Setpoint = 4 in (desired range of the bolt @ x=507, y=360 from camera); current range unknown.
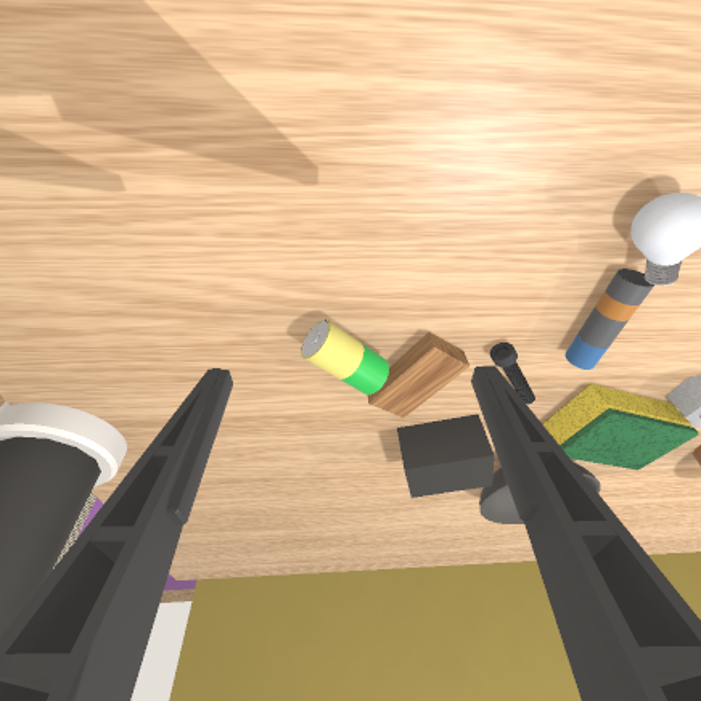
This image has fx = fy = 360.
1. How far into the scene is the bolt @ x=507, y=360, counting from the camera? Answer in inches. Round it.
9
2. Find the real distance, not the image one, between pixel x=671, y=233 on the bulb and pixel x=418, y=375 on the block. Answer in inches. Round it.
6
